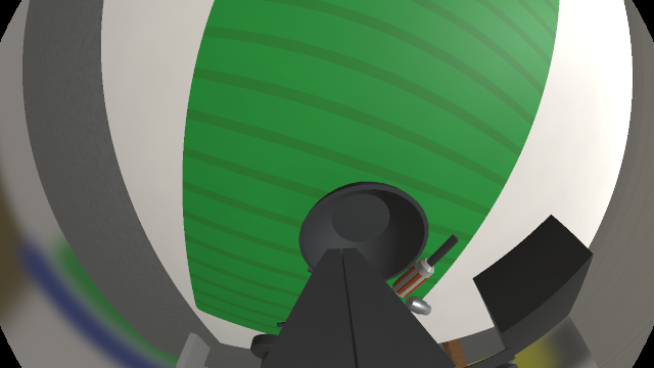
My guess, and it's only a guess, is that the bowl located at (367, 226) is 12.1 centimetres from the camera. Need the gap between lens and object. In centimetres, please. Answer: 16.7
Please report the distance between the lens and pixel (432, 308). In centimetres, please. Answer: 22.6
